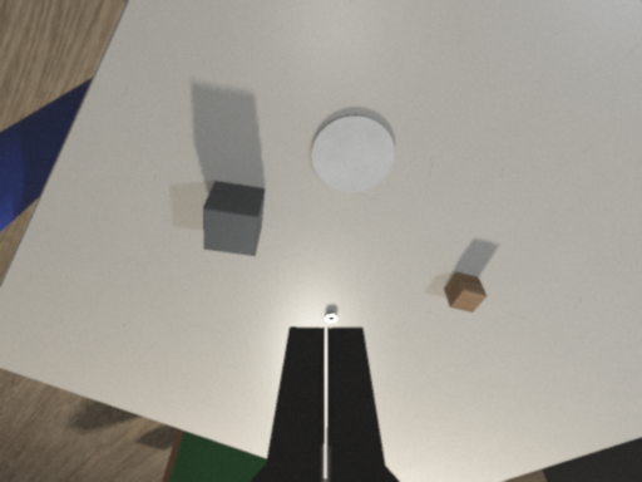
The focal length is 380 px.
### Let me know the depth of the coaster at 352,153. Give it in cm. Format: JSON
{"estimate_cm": 39.2}

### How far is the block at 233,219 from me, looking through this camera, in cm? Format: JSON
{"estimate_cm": 38.2}

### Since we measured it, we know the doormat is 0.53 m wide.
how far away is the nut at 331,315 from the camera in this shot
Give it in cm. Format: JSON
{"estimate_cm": 54.7}

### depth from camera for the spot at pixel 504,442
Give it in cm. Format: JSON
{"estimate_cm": 82}

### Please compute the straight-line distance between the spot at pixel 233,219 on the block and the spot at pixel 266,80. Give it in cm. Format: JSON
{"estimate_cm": 13.6}

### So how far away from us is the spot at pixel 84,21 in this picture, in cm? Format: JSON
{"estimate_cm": 98.6}

